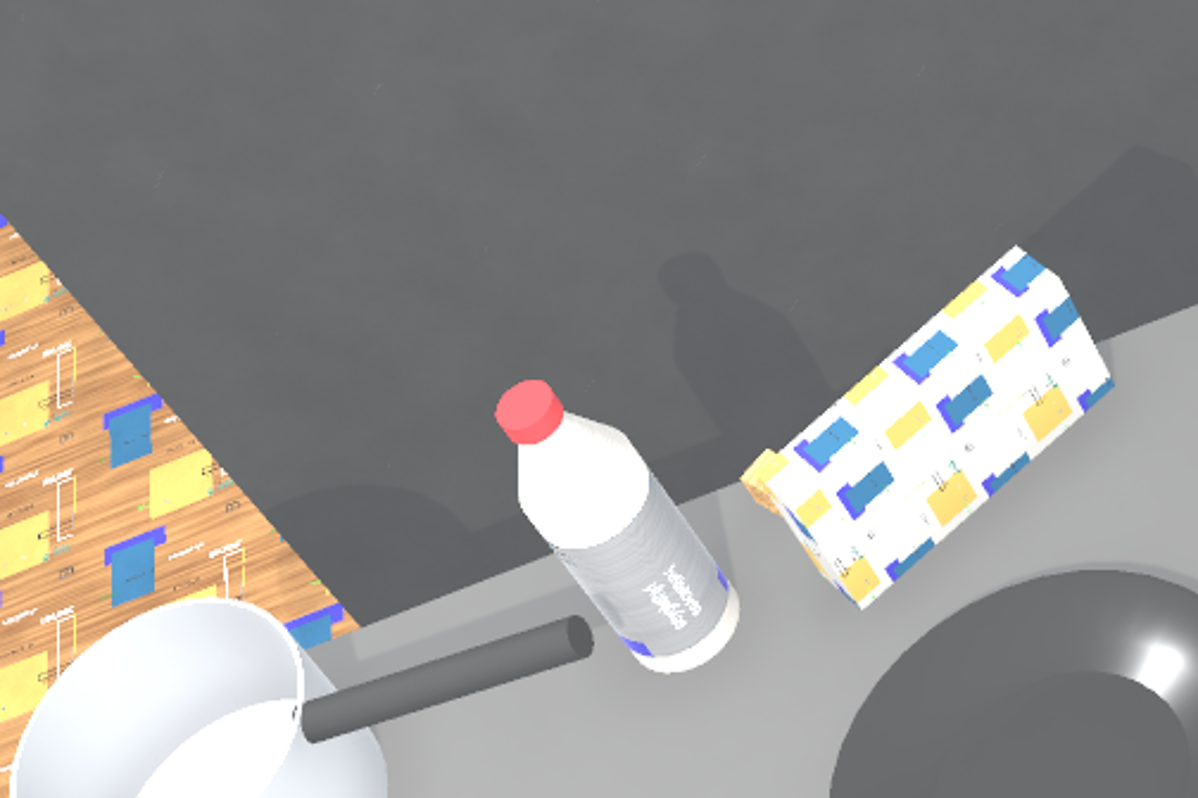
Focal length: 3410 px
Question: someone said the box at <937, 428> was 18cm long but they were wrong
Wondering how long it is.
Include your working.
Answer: Distance from the camera ≈ 171.4 cm
Opposite edges: (803, 546), (1073, 310)
Size in pixels = √((1073 − 803)² + (546 − 310)²) = 359 px
True size = distance from the camera × size in pixels ÷ focal length = 171.4 × 359 ÷ 3410 = 18.0 cm
